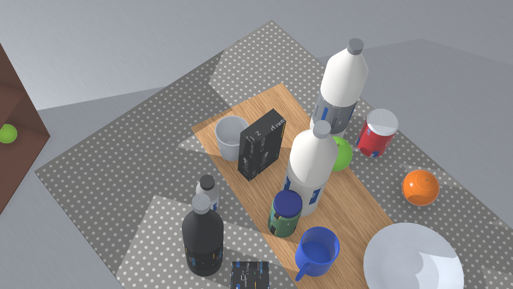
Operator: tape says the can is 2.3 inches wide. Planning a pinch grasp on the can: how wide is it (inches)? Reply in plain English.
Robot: The can has a width of 2.3 inches.
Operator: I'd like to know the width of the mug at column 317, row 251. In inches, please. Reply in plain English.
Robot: The physical width of the mug at column 317, row 251 comes out to 2.9 inches.
